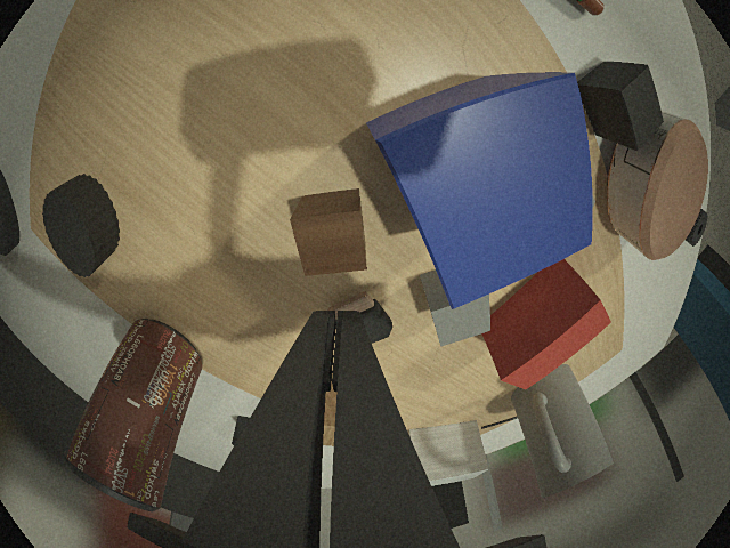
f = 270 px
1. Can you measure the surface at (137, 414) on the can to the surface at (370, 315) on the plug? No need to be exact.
Around 0.15 m, point to point.
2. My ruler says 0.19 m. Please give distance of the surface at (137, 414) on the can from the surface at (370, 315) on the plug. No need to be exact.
Straight line: 0.19 m.
